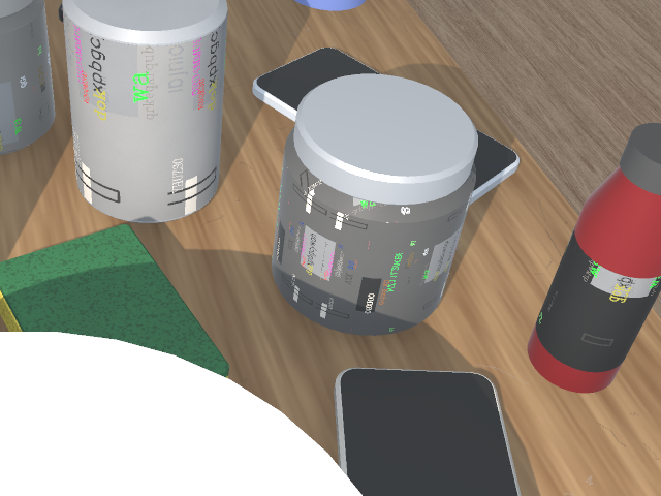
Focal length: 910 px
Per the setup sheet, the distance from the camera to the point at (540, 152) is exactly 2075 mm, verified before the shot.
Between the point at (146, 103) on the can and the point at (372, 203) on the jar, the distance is 117 mm.
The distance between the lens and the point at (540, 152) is 2075 mm.
